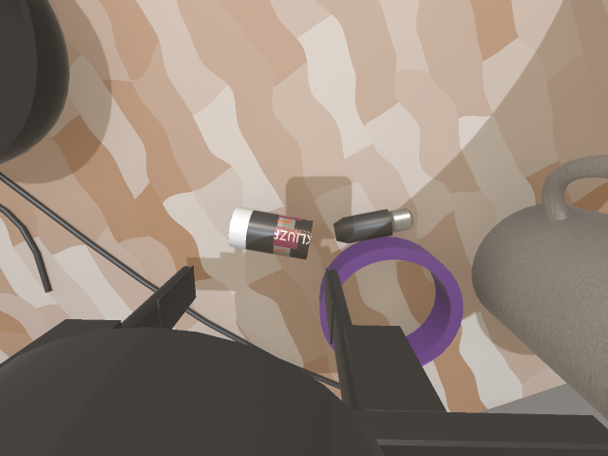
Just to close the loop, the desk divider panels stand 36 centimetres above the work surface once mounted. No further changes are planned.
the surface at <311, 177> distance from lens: 19 centimetres.
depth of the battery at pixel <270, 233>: 17.4 centimetres.
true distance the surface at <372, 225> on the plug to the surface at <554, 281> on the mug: 9.1 centimetres.
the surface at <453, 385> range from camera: 22.7 centimetres.
